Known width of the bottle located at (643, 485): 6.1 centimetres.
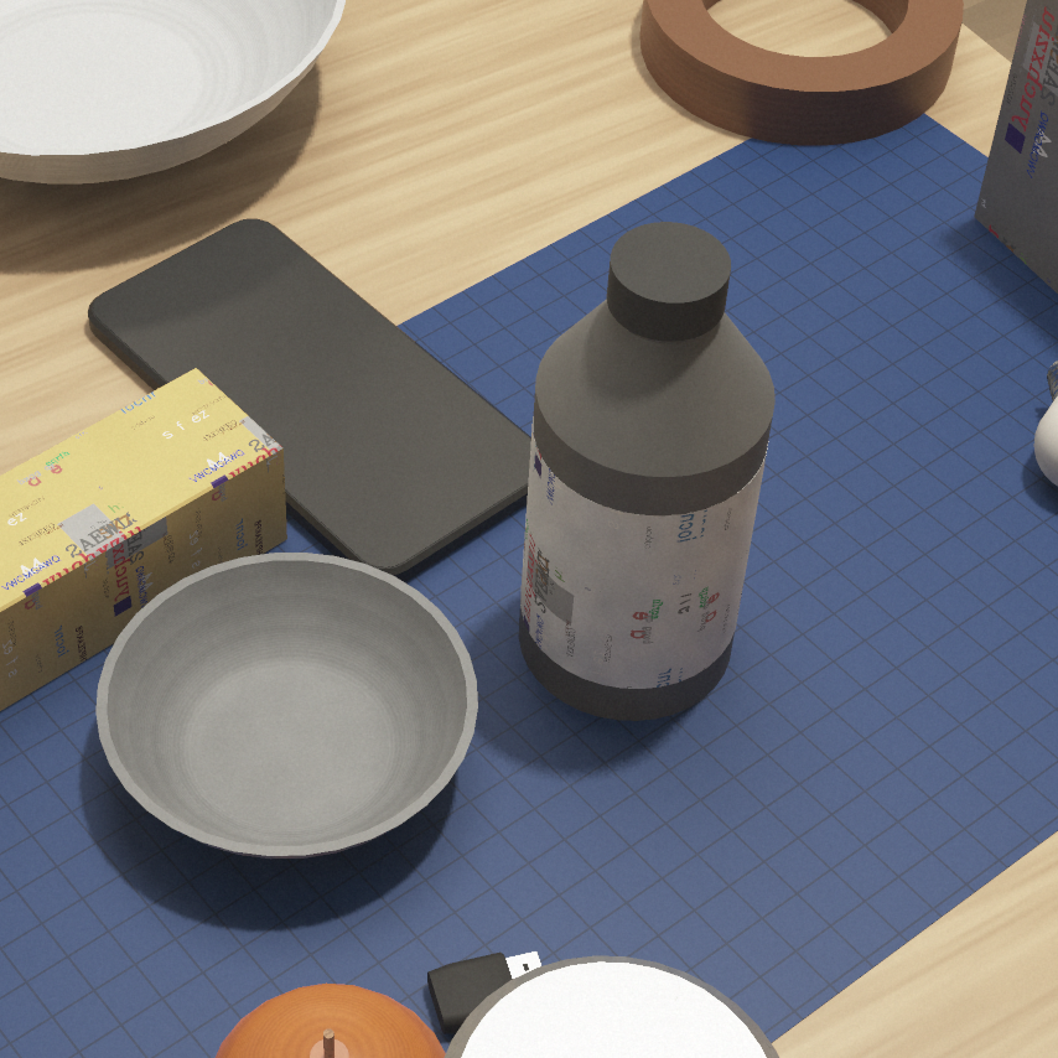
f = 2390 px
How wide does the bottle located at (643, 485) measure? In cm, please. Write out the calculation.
Actual span = 6.1 cm (given)
Answer: 6.1 cm
